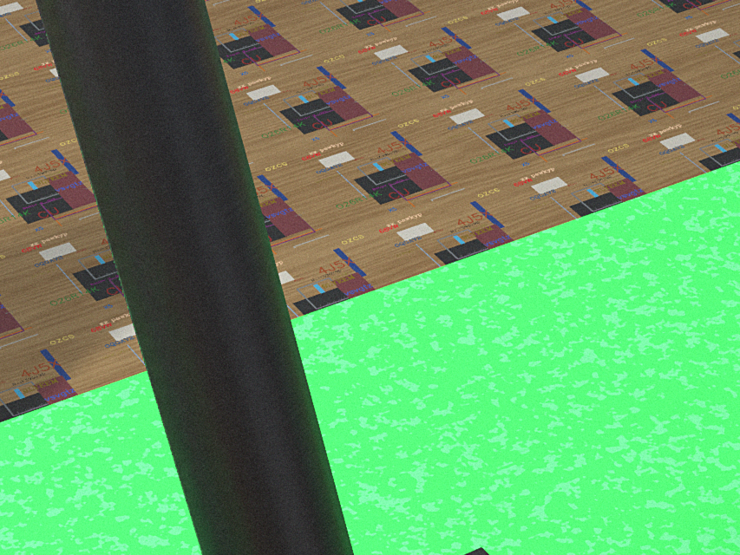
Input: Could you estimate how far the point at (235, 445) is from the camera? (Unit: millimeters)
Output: 1075 mm.
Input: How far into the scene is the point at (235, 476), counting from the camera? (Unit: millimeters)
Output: 1081 mm.
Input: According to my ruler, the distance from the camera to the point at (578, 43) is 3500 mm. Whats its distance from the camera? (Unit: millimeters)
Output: 3500 mm.
